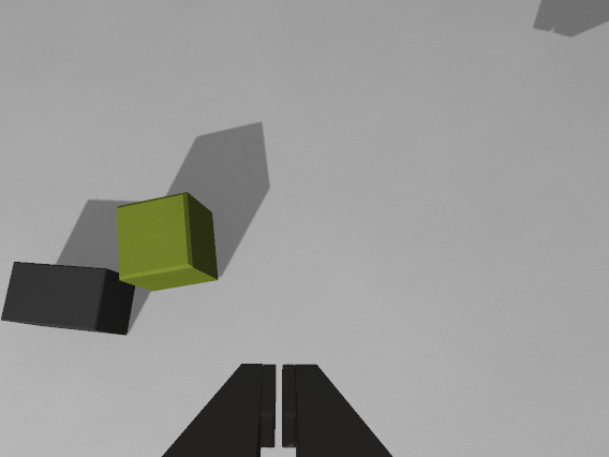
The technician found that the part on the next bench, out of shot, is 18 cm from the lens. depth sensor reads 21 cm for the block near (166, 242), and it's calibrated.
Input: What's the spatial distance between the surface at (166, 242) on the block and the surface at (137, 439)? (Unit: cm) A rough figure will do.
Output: 8
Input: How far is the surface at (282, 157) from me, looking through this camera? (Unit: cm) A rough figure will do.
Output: 24
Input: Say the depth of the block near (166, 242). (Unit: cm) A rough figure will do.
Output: 21
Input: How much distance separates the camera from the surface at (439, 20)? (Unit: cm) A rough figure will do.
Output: 25
